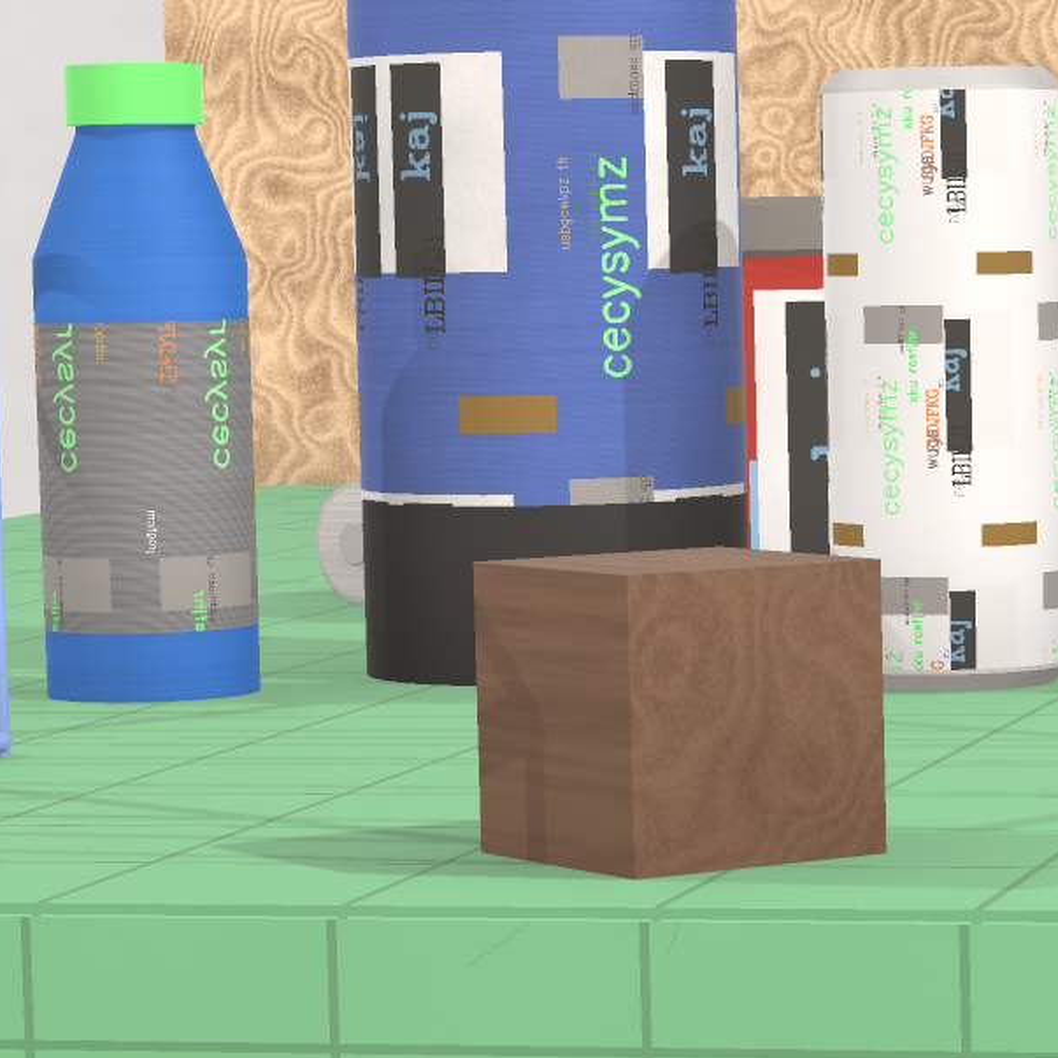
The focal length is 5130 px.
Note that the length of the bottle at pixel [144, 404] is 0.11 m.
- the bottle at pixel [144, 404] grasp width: 0.036 m.
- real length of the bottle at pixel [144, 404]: 0.11 m.
